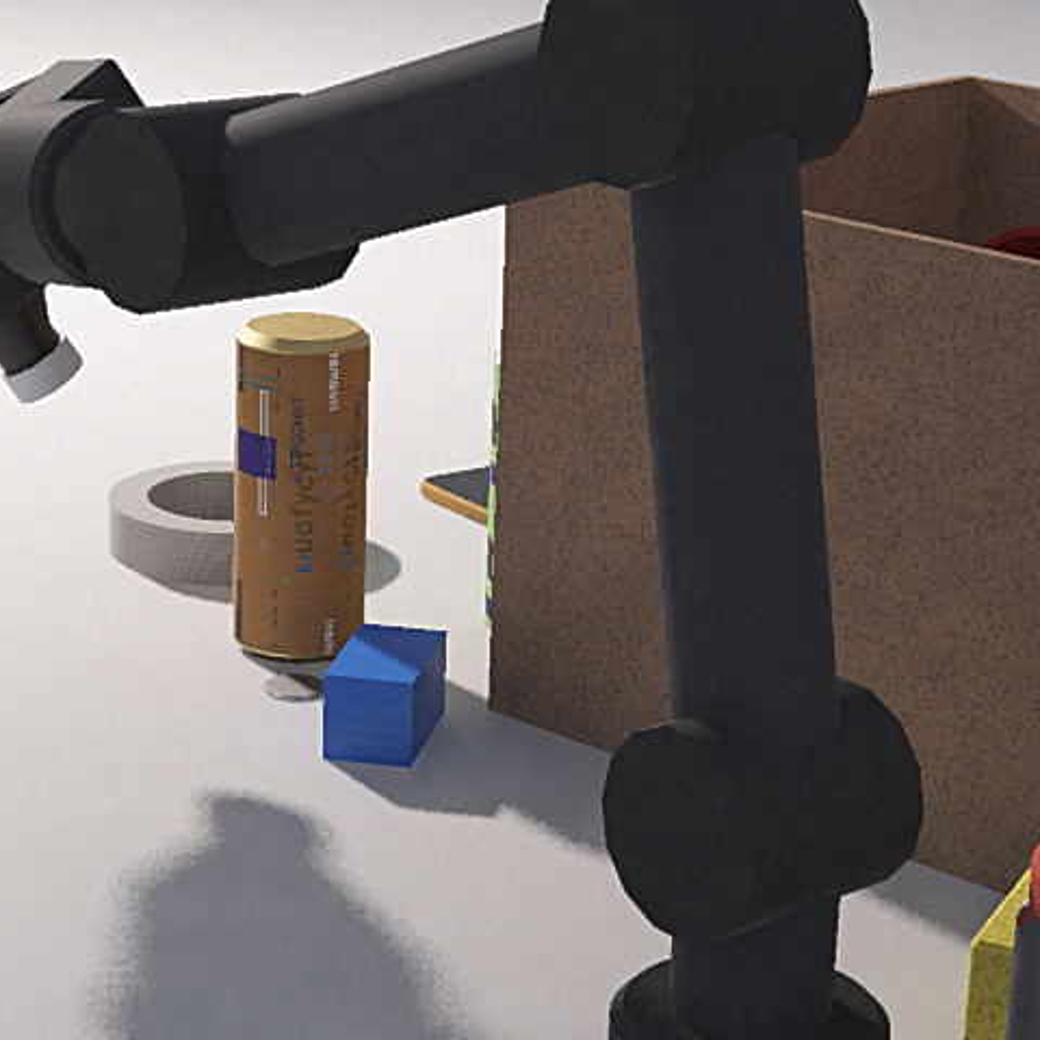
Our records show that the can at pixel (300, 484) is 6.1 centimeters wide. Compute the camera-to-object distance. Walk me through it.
Actual size ≈ 6.1 cm (your figure)
Endpoints: (234, 486), (366, 488)
Size in pixels = √((366 - 234)² + (488 - 486)²) = 132 px
Focal length ≈ 3140 px
Depth = focal length × actual size / size in pixels = 3140 × 6.1 / 132 = 145.1 cm
